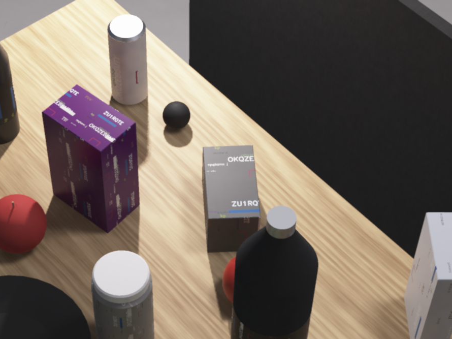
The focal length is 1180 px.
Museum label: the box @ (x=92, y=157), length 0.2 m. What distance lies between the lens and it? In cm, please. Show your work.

True span = 20.0 cm (given)
Endpoints: (84, 89), (104, 231)
Apparent span = √((104 − 84)² + (231 − 89)²) = 143 px
Distance = focal length × true span ÷ apparent span = 1180 × 20.0 ÷ 143 = 165.0 cm
